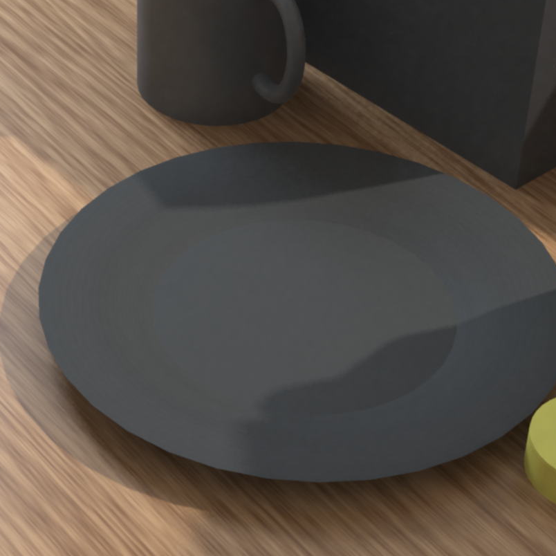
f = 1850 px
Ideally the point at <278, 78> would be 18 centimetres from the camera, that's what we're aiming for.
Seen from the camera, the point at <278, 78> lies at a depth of 101.8 centimetres.
